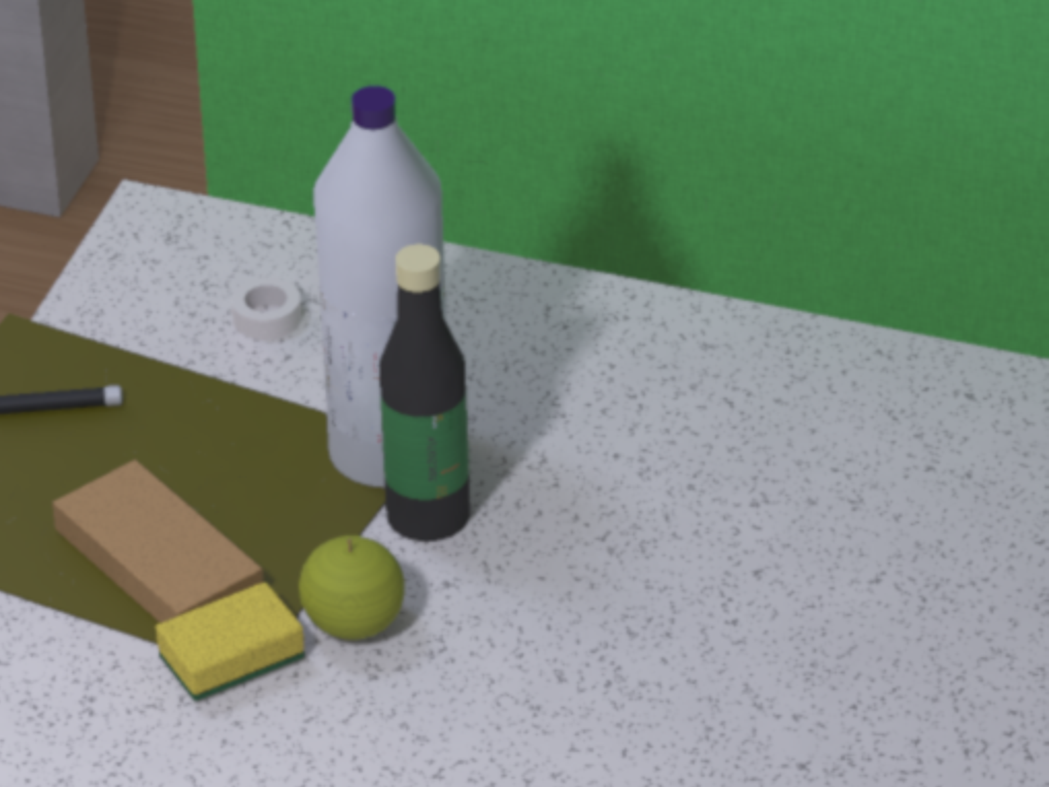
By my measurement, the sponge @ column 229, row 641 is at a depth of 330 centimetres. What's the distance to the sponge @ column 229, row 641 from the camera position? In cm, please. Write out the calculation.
Distance ≈ 330.0 cm, as given
No estimate is needed, so the answer is 330.0 cm.
